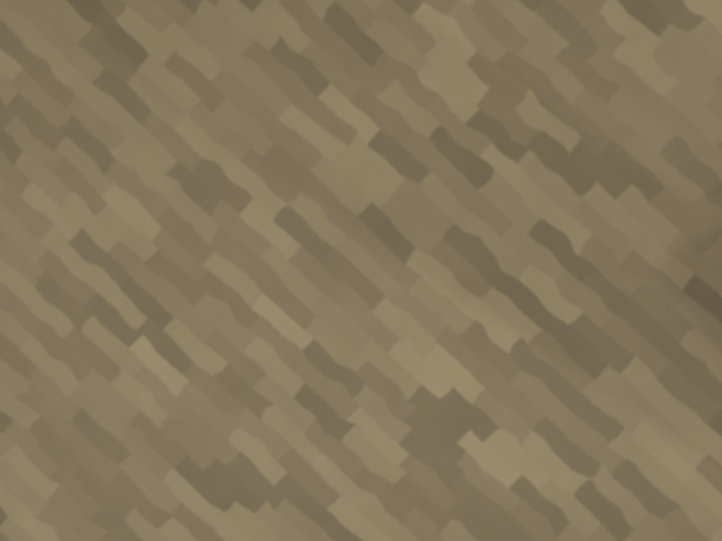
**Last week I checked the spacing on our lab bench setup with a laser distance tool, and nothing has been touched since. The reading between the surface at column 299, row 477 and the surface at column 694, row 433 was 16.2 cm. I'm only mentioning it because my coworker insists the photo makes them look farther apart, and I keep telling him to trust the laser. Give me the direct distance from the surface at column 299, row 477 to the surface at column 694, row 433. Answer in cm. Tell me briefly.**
It's 16.2 cm.

